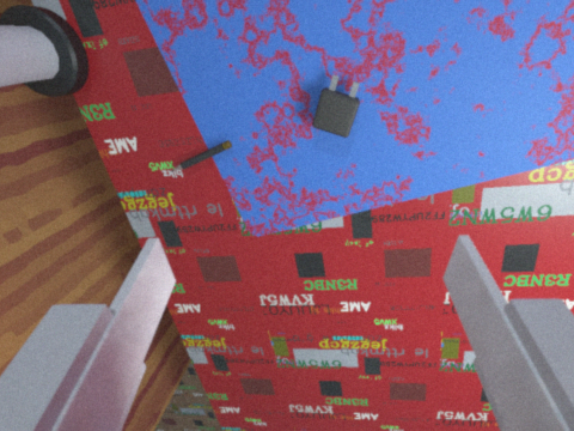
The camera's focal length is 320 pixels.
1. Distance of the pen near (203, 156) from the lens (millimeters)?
Relative to the camera, the pen near (203, 156) sits at a depth of 406 mm.
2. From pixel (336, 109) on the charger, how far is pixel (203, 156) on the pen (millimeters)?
Pixel (336, 109) on the charger and pixel (203, 156) on the pen are 173 mm apart.
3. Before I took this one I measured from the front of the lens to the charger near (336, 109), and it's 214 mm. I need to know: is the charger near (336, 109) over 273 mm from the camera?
No
